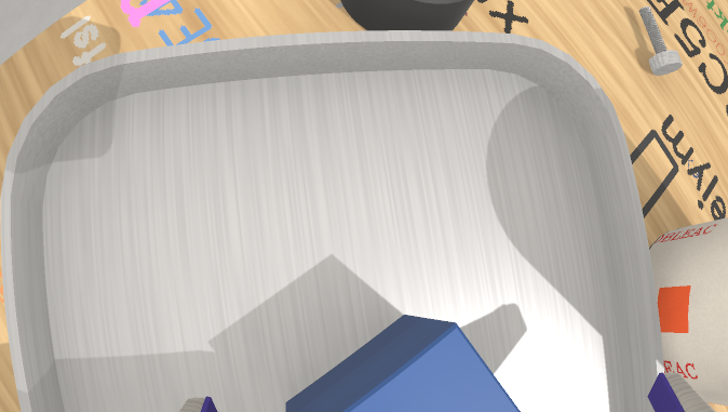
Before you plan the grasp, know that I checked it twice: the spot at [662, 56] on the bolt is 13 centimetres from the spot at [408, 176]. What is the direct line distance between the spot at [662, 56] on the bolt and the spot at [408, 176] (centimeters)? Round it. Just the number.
13
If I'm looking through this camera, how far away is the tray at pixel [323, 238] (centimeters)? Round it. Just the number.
13
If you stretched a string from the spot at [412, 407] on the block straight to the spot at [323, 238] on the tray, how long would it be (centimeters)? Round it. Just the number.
6
